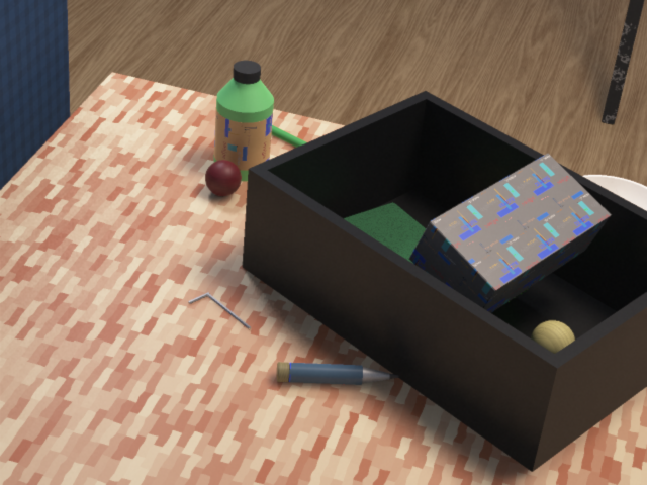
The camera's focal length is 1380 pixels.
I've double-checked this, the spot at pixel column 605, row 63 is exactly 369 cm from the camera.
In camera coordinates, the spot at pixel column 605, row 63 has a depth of 369 cm.
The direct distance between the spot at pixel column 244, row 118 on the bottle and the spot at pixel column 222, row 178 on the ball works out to 7 cm.
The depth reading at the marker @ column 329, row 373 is 130 cm.
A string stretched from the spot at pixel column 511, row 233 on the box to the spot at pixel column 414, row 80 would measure 225 cm.
